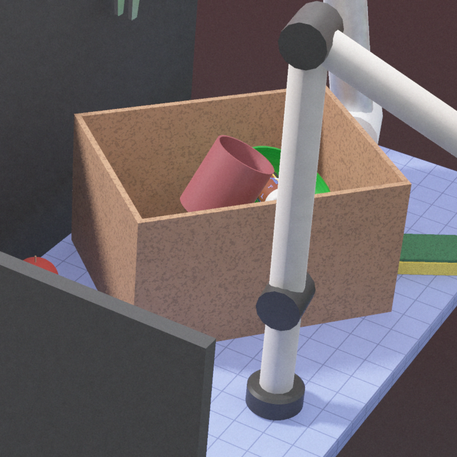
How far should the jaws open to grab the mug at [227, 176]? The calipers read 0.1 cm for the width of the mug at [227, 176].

0.1 cm can't be right. It looks like about 0.1 m.

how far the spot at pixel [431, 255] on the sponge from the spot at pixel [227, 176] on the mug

It comes to 0.4 m.

